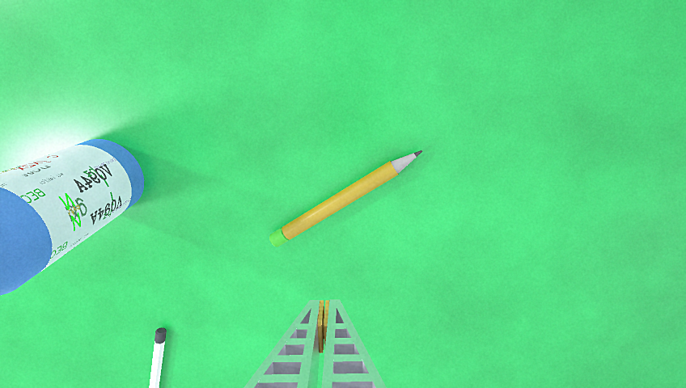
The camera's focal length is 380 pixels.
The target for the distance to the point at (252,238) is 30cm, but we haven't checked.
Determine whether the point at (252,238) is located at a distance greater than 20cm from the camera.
yes
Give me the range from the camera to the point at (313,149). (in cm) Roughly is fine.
24
